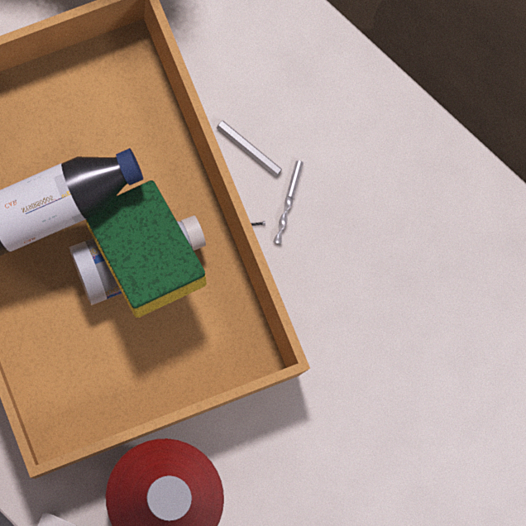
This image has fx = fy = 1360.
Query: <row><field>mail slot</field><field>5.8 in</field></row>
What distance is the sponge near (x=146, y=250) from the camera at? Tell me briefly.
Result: Close to 46.4 in.
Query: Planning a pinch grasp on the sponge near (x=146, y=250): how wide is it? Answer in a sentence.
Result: That'd be about 2.8 in.
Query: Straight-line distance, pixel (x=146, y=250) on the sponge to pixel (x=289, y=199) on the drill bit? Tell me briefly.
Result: Roughly 6.8 in in a straight line.
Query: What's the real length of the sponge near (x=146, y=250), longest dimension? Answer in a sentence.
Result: It's about 4.3 in long.
